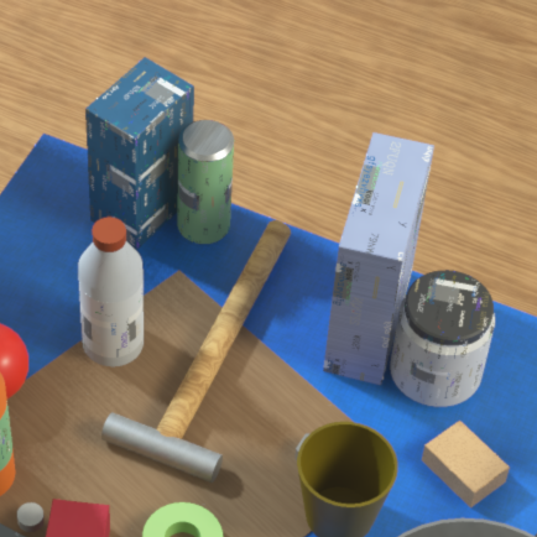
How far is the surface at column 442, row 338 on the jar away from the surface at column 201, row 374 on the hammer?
0.23 m

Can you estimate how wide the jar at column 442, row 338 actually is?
0.08 m

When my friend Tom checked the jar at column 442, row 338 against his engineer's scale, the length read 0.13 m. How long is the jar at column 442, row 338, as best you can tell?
0.13 m

